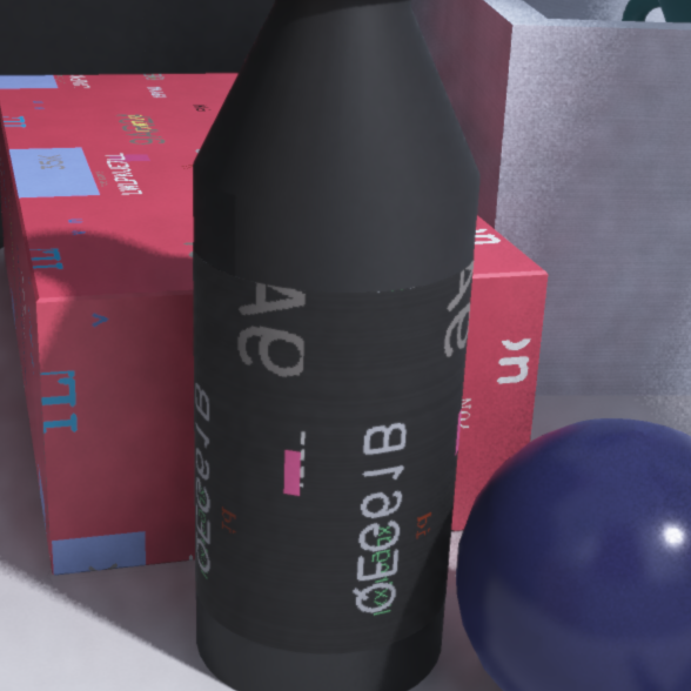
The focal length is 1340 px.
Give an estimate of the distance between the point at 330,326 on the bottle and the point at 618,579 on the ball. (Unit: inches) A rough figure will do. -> 3 in
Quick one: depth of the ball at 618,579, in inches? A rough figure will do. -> 10 in
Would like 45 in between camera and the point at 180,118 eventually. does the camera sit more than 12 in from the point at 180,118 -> yes
